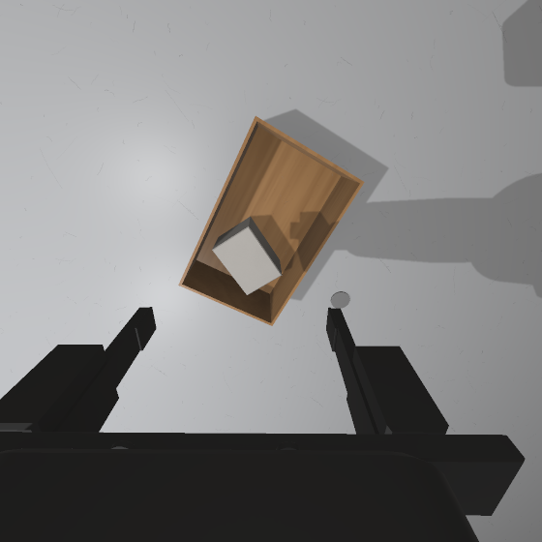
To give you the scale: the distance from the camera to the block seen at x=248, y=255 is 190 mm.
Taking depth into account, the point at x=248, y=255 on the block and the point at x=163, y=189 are 80 mm apart.
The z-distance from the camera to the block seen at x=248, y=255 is 190 mm.
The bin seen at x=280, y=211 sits 208 mm from the camera.
